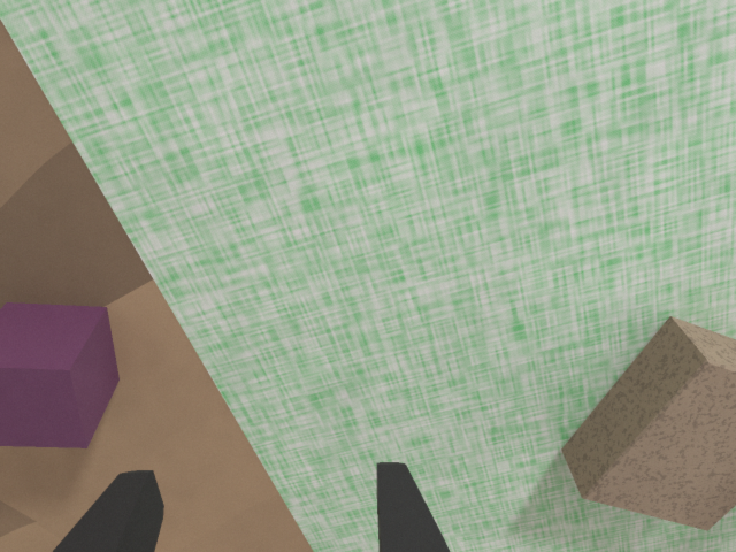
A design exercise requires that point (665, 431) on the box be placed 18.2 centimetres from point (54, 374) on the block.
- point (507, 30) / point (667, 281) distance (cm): 11
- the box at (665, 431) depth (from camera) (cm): 21.4
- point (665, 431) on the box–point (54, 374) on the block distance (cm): 21.1
